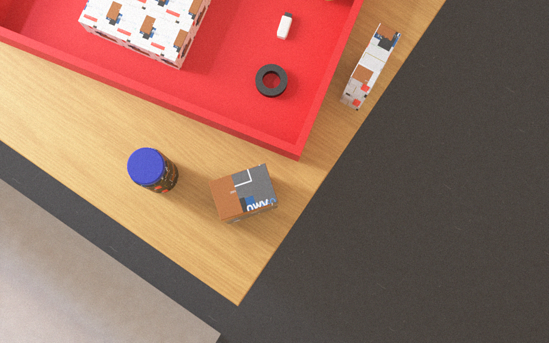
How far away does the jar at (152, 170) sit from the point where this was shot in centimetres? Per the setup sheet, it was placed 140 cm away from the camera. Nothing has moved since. 140 cm
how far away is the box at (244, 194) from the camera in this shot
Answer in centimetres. 136.9 cm
